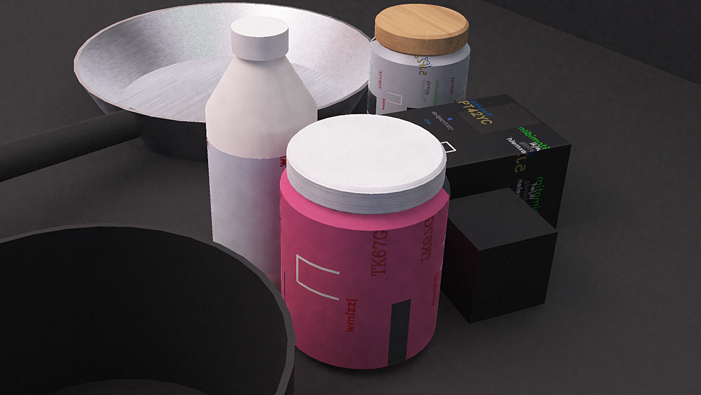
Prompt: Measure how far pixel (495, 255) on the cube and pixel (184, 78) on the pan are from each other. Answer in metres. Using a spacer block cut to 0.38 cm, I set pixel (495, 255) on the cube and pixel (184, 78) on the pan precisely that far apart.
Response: That 0.38 cm doesn't fit this picture. I'd estimate 0.379 m.

